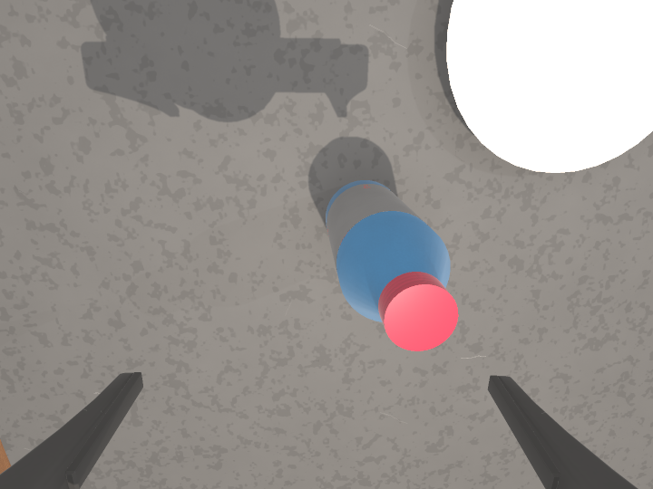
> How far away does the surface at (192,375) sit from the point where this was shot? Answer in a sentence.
The surface at (192,375) sits 347 millimetres from the camera.
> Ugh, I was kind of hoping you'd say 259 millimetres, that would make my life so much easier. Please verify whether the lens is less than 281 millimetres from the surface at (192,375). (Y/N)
N
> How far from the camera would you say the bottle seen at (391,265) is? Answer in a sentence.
Along the camera's viewing axis, the bottle seen at (391,265) is 182 millimetres out.
